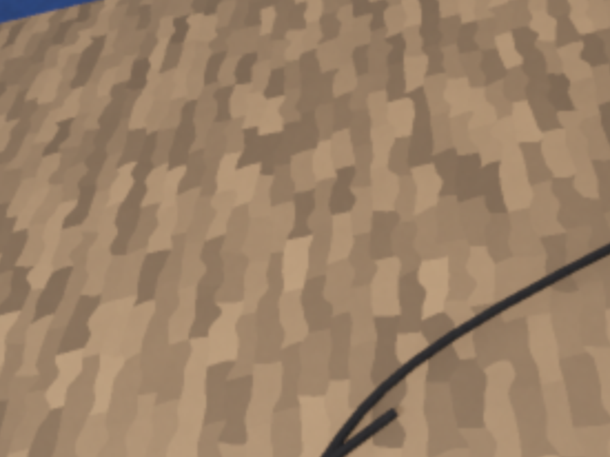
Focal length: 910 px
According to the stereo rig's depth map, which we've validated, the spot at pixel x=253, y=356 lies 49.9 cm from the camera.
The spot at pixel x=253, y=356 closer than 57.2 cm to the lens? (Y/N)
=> Y
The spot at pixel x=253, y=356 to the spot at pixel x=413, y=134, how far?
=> Approx. 20.4 cm
